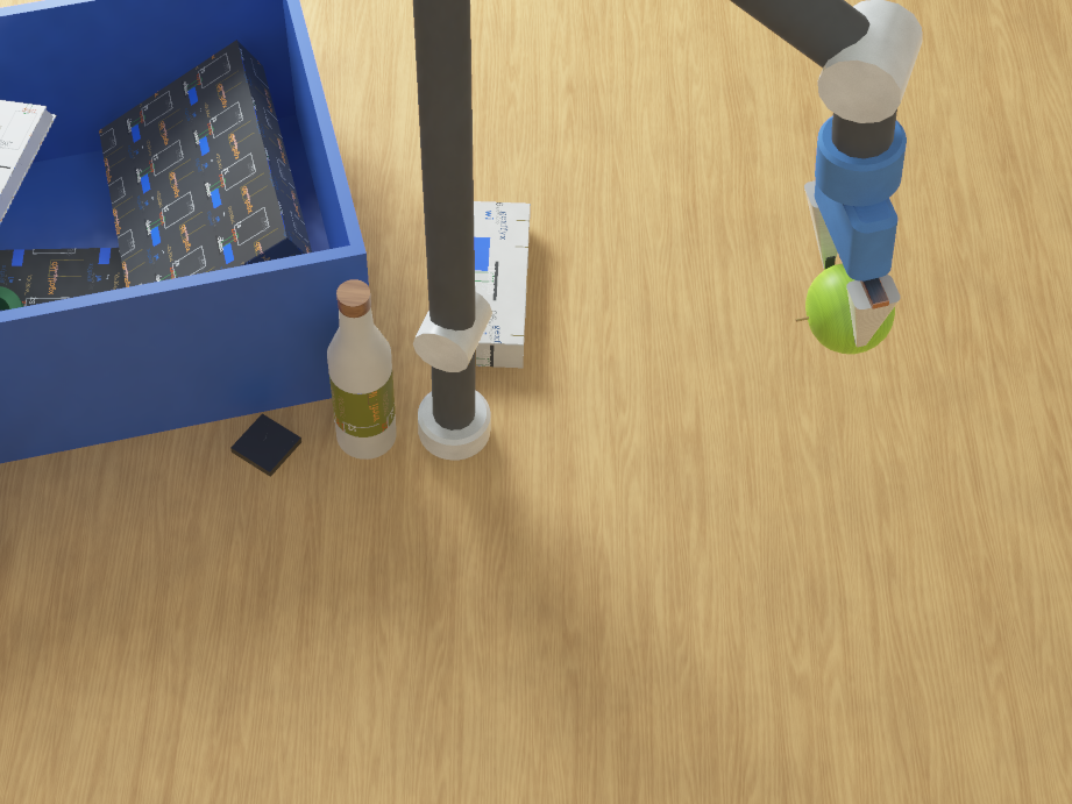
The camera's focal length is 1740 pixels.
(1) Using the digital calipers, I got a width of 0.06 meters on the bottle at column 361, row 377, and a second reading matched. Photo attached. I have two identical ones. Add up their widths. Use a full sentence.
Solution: That would be 0.12 meters.
